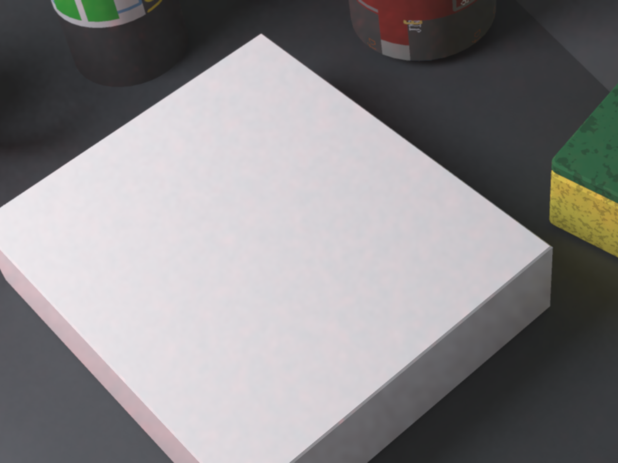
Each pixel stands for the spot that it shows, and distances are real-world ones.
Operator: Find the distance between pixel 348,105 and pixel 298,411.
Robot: That's roughly 152 mm.
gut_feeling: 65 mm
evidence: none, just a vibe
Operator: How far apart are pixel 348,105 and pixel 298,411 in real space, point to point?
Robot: It comes to 152 mm.
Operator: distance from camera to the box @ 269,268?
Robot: I'd say 490 mm.
